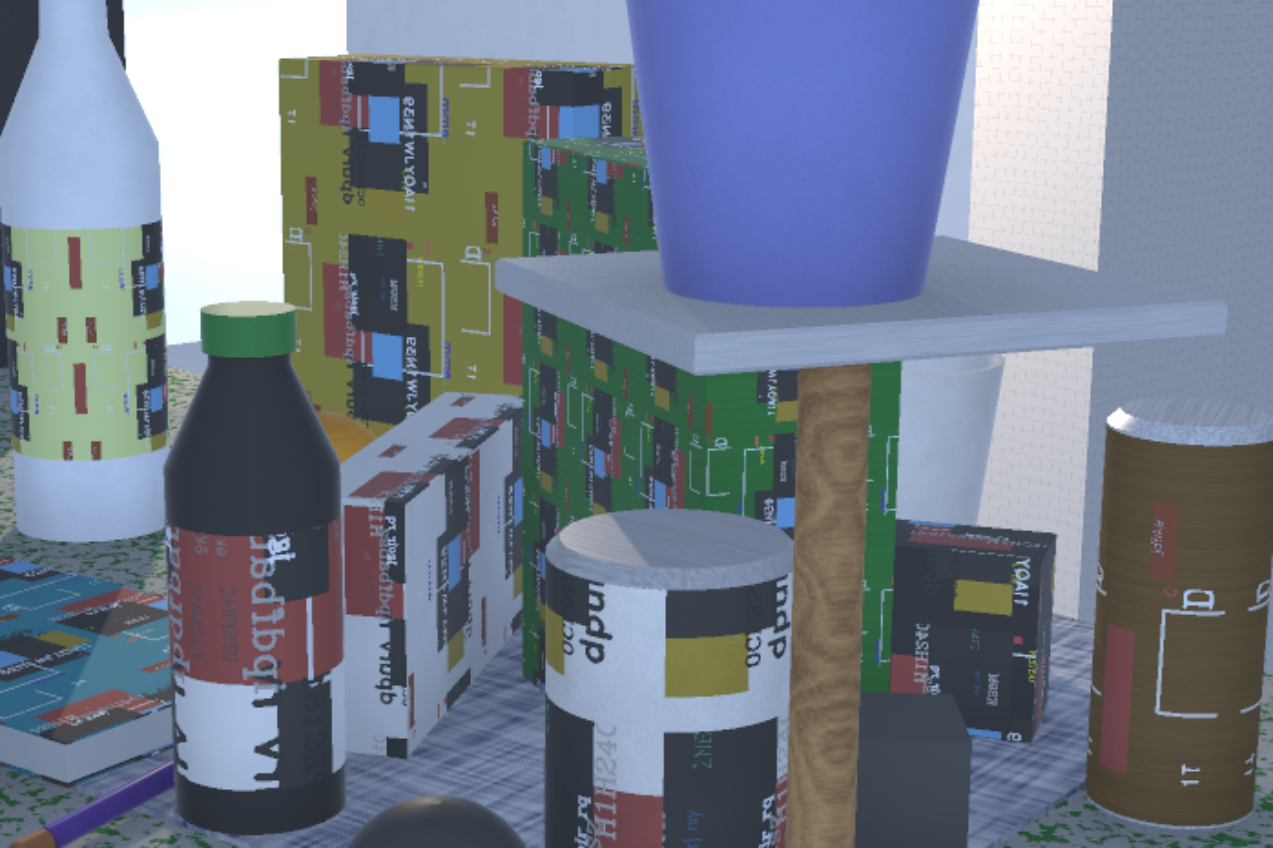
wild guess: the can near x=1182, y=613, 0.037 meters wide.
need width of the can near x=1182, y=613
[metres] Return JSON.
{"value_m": 0.052}
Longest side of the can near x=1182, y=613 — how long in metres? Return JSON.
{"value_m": 0.139}
